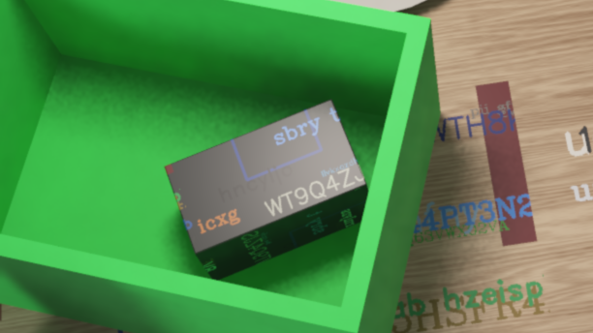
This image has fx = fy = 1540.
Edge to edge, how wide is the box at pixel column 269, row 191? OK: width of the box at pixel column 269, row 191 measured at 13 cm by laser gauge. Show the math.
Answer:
Real span = 13.0 cm (as stated)
So the width is 13.0 cm.
